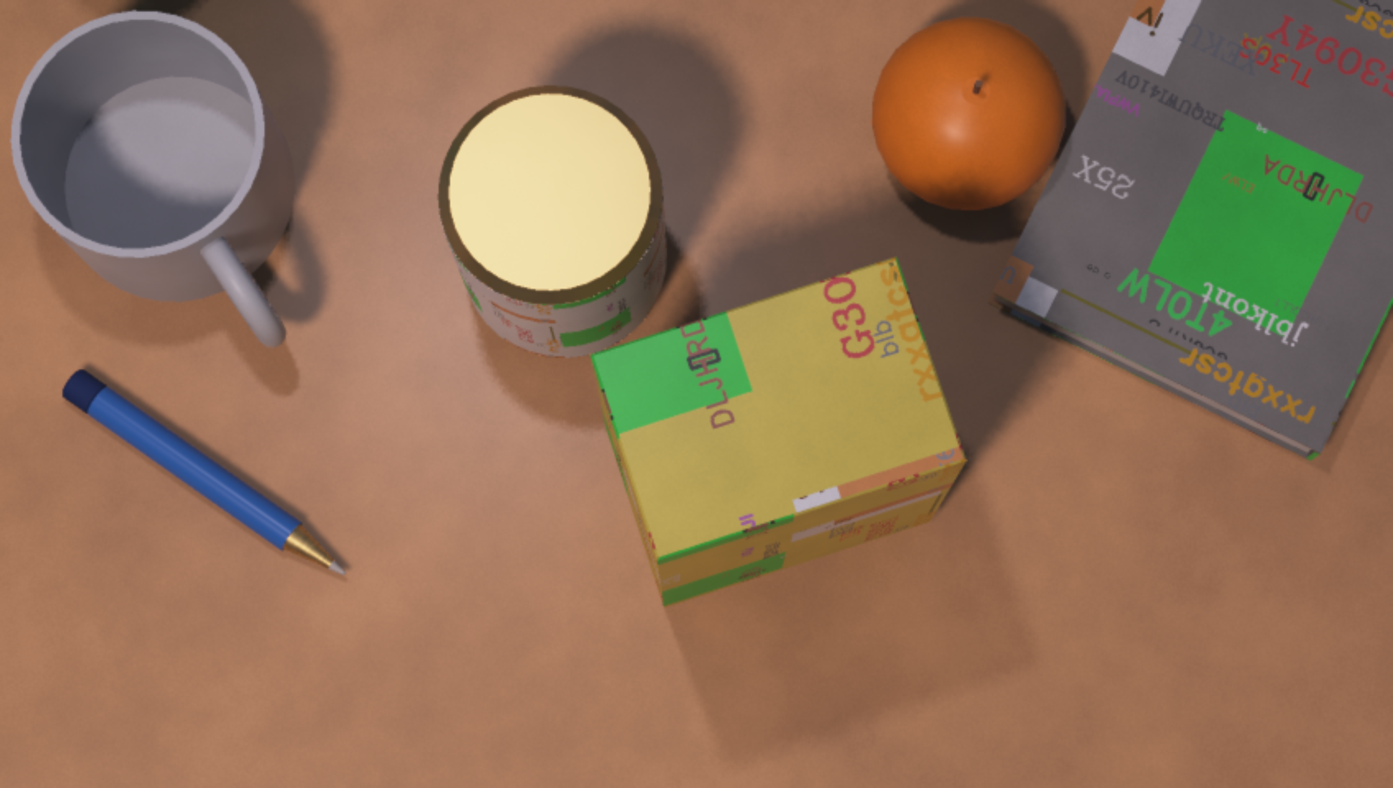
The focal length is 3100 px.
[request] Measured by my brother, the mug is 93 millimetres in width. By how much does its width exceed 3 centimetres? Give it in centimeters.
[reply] 6.3
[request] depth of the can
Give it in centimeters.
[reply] 87.2
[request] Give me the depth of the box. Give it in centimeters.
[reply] 81.9
